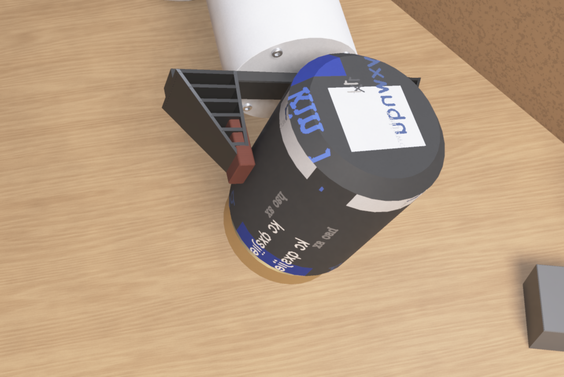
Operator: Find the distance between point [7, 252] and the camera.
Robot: Around 0.478 m
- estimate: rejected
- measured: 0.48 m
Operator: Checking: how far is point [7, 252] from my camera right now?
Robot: 0.48 m
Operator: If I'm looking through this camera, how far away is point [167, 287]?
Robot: Around 0.463 m
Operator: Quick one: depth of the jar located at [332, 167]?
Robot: Around 0.235 m
